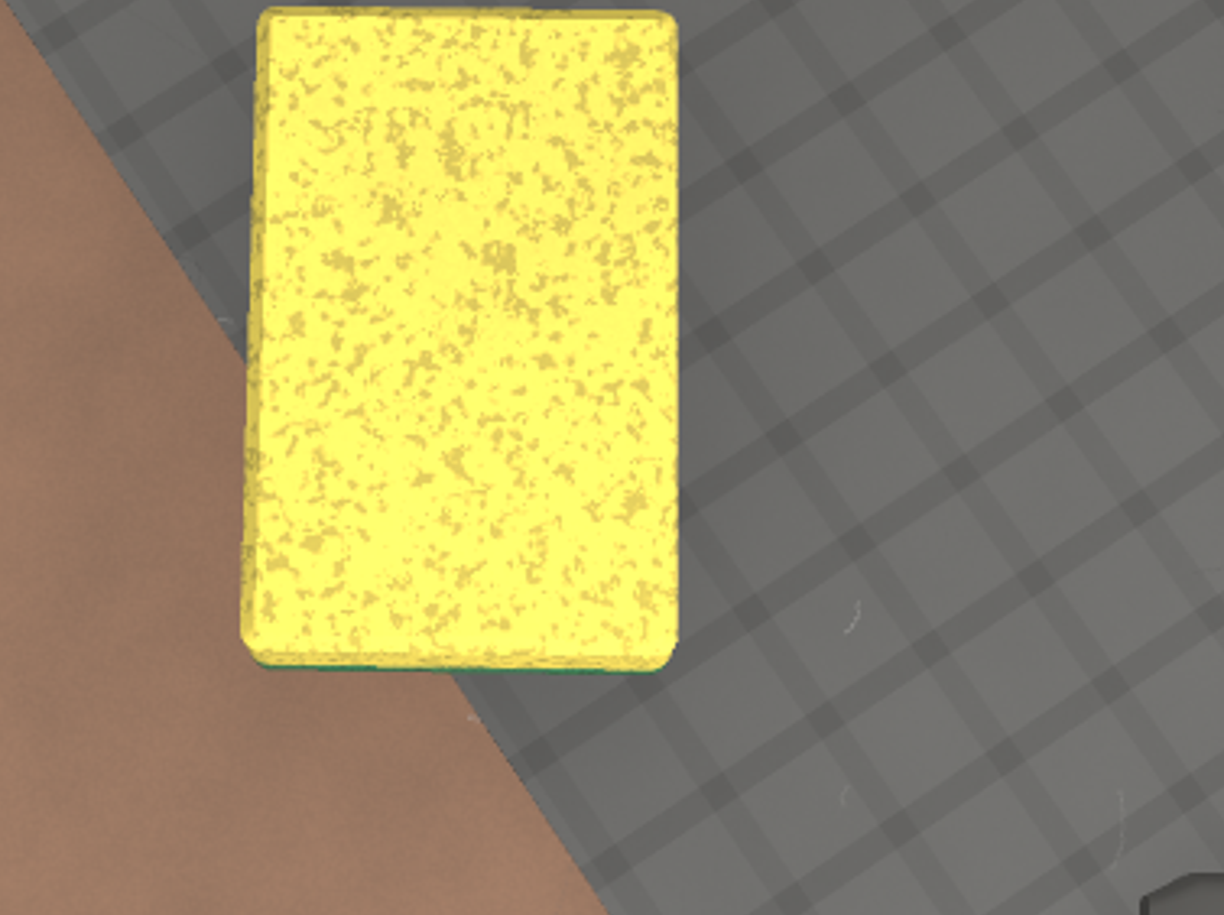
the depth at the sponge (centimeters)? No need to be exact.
46 cm
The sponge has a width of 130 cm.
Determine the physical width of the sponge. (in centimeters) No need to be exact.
I think there's been a mix-up: it looks like 6 cm, not 130 cm.
